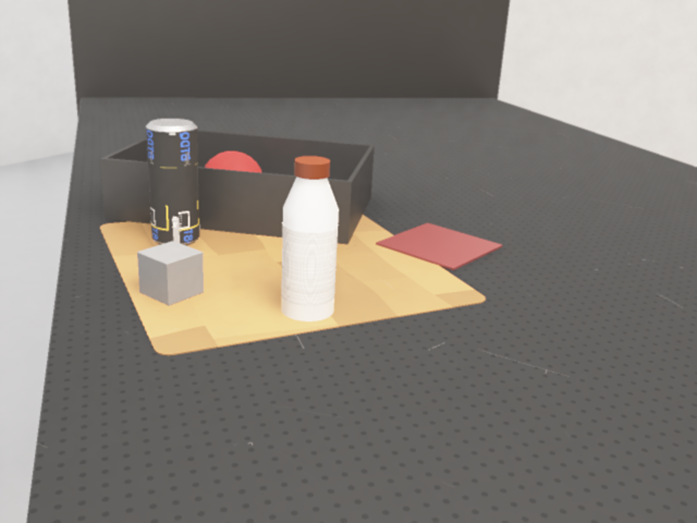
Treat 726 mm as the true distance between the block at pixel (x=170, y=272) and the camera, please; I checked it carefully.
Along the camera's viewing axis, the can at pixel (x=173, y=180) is 859 mm out.
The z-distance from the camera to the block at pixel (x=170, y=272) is 726 mm.
